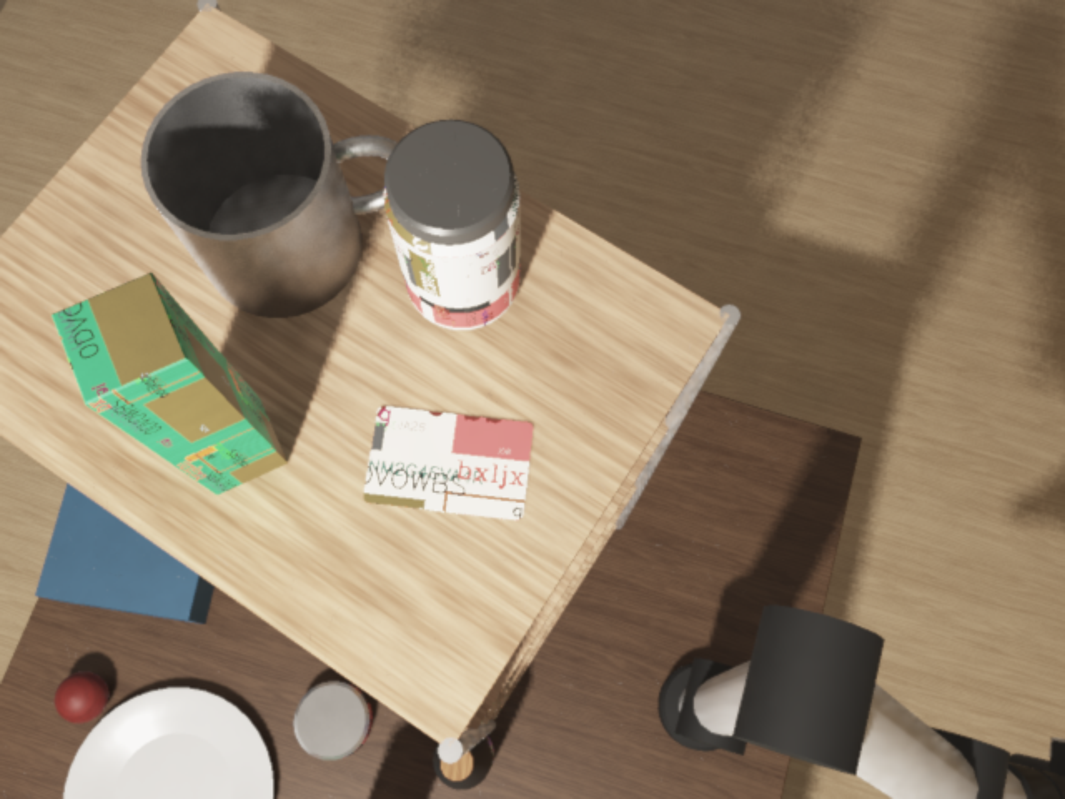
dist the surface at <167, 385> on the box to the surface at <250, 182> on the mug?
My estimate is 23.4 centimeters.
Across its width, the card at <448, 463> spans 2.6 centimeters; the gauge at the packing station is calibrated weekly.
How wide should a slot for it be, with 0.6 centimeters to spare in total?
That comes to 3.2 centimeters.
